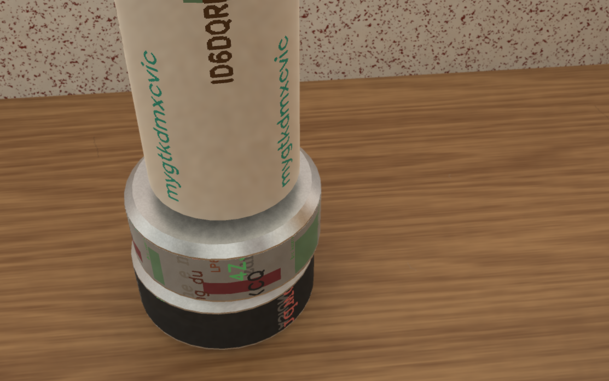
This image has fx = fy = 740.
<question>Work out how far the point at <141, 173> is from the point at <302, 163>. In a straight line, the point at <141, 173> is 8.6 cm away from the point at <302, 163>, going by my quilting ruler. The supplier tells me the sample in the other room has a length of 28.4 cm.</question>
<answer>The straight-line distance between the point at <141, 173> and the point at <302, 163> is 8.6 cm.</answer>
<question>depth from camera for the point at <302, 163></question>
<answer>The z-distance from the camera to the point at <302, 163> is 40.3 cm.</answer>
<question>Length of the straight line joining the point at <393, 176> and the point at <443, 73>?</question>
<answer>Straight-line distance, the point at <393, 176> to the point at <443, 73>: 13.8 cm.</answer>
